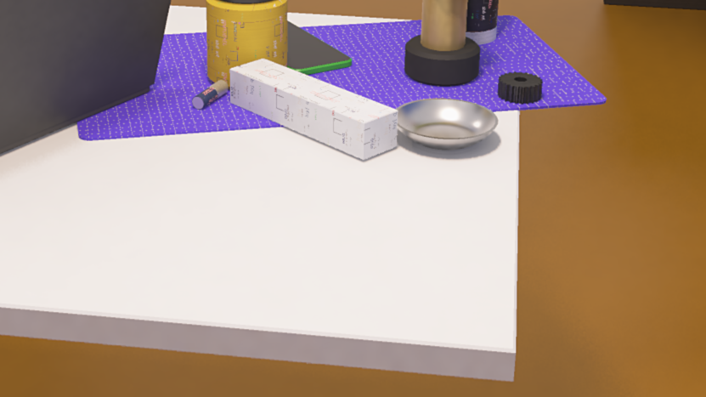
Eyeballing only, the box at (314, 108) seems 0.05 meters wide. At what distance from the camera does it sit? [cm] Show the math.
Physical size ≈ 5.5 cm
Endpoints: (303, 133), (323, 82)
Size in pixels = sqrt((323 - 303)^2 + (133 - 82)^2) = 55 px
Focal length ≈ 1320 px
Depth = focal length * physical size / size in pixels = 1320 * 5.5 / 55 = 132.0 cm
